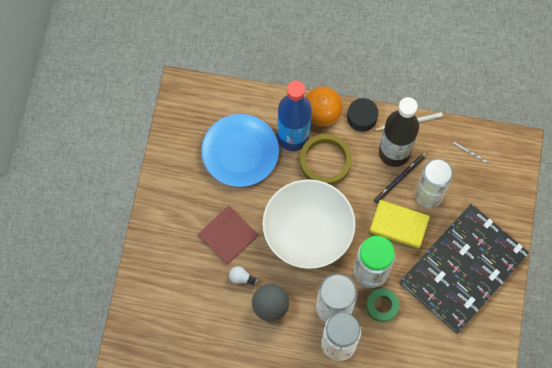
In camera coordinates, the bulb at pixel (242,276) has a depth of 214 centimeters.
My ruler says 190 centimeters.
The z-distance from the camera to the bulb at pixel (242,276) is 190 centimeters.
